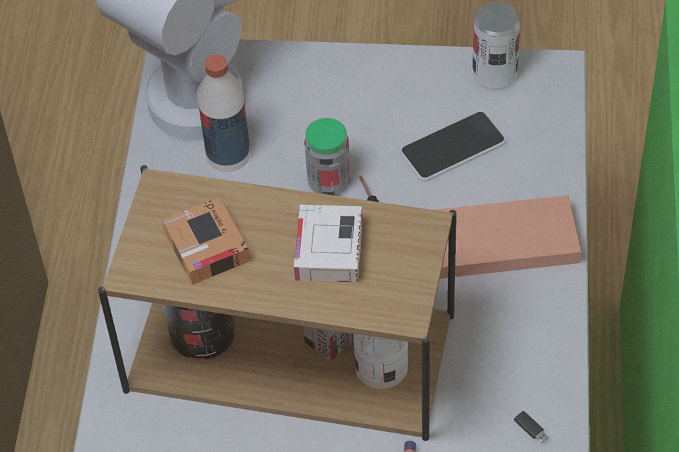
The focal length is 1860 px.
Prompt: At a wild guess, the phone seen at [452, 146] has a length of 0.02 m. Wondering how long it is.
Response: 0.14 m

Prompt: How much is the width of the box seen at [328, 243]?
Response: 0.08 m

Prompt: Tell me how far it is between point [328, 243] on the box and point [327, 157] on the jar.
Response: 0.32 m

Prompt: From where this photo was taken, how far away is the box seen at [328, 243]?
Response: 2.23 m

